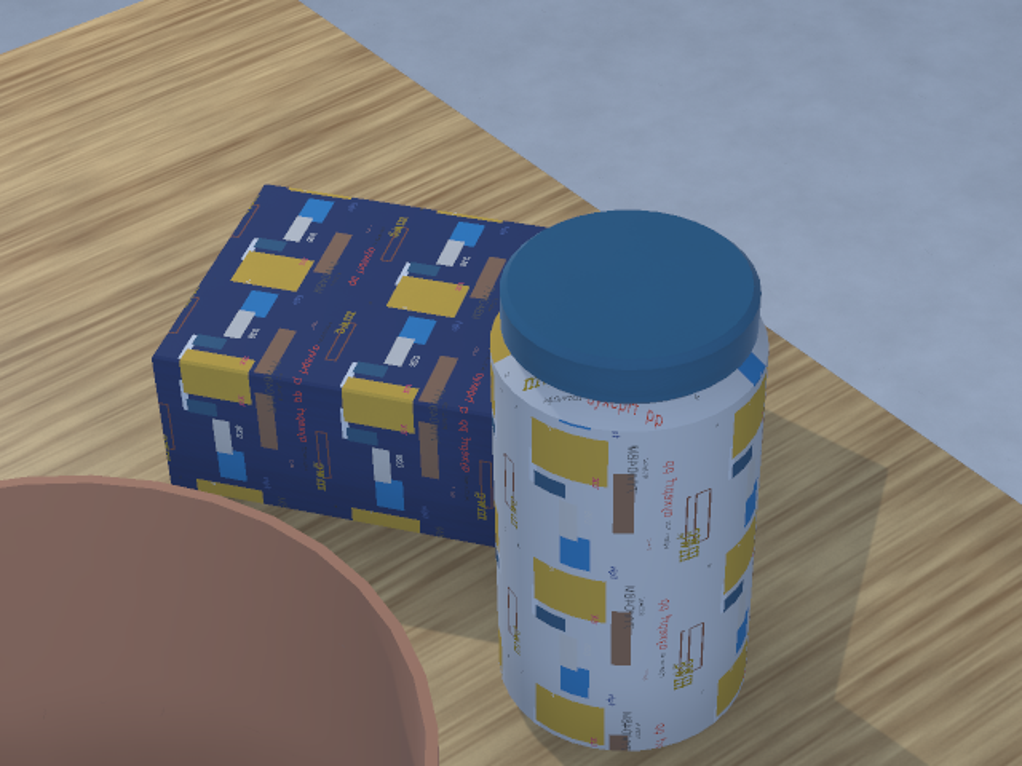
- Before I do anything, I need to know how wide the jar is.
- 7 centimetres.
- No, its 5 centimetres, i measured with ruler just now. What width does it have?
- 5 centimetres.
